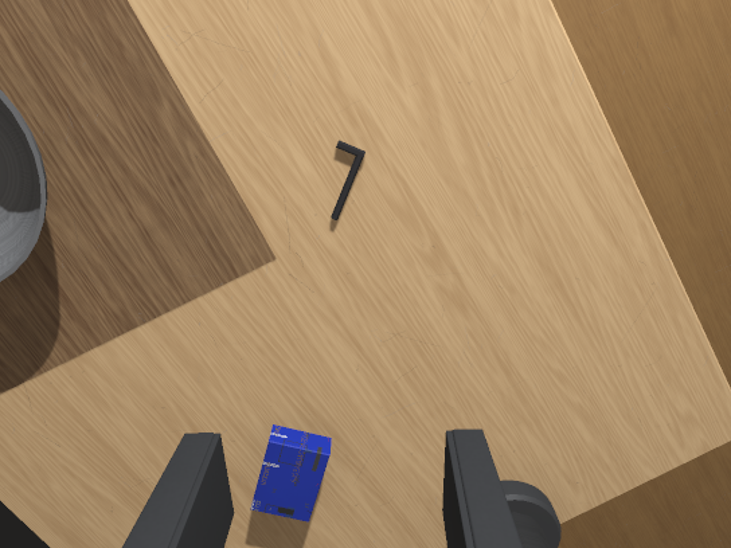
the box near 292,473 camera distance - 42.6 centimetres
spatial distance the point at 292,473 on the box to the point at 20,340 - 22.8 centimetres
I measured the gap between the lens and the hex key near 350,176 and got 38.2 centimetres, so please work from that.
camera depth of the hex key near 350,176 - 38.2 centimetres
